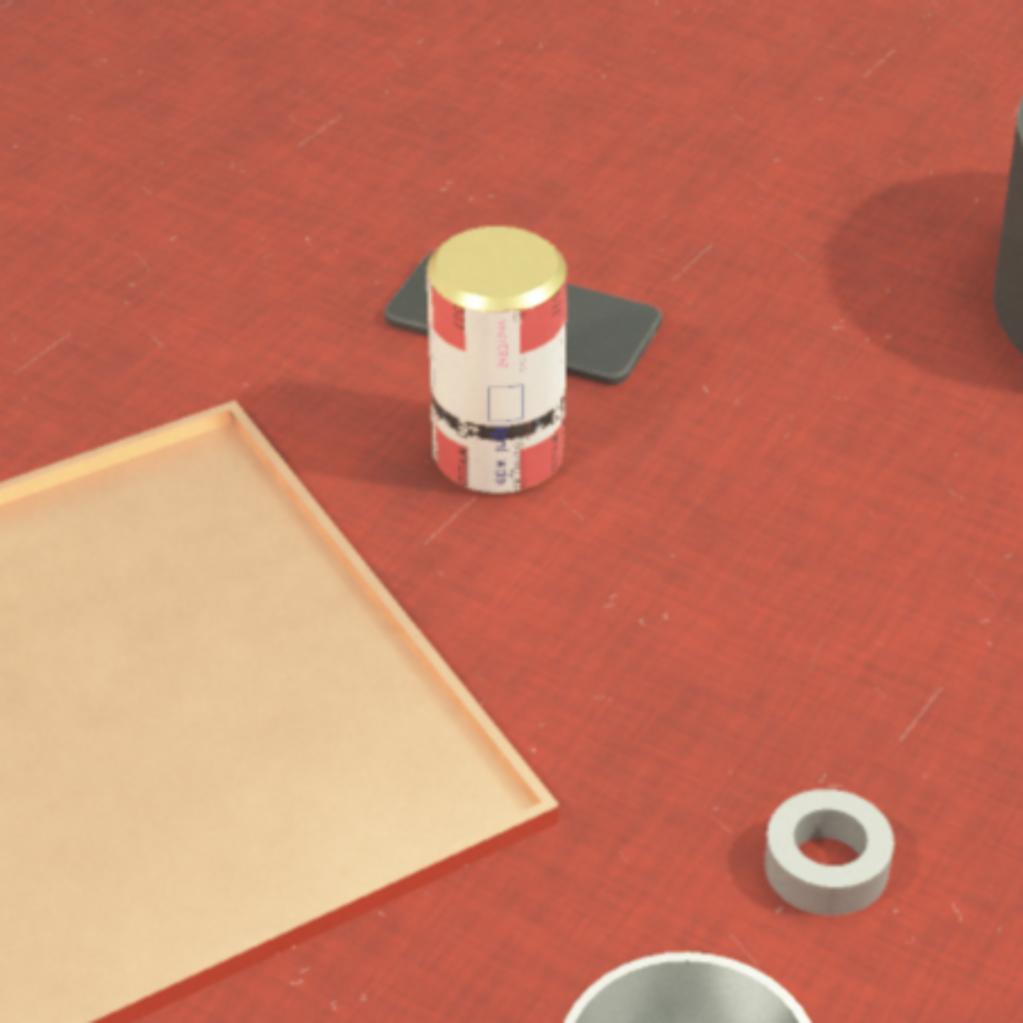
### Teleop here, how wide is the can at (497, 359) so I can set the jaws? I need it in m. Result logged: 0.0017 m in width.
About 0.06 m, going by the photo. Is 0.0017 m a typo?

